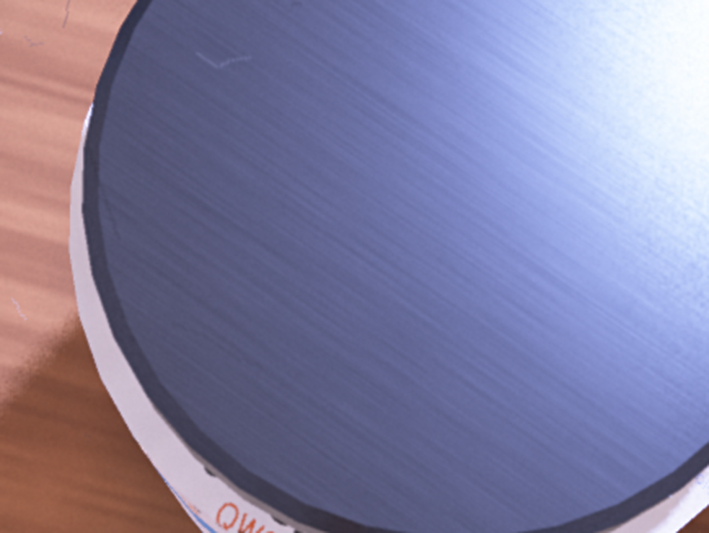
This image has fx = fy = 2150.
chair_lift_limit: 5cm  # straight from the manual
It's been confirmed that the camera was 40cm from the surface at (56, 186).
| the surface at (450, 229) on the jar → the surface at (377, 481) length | 3.2cm. |
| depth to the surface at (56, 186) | 40cm. |
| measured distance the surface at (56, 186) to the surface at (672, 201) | 16.5cm. |
